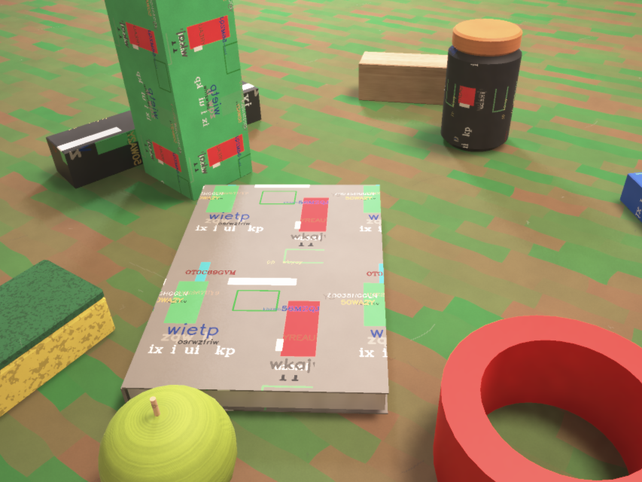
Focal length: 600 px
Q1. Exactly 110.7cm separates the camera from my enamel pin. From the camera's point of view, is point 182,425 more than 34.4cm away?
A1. no

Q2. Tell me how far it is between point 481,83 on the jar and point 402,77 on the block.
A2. 13.8cm

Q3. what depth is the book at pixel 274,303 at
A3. 36.9cm

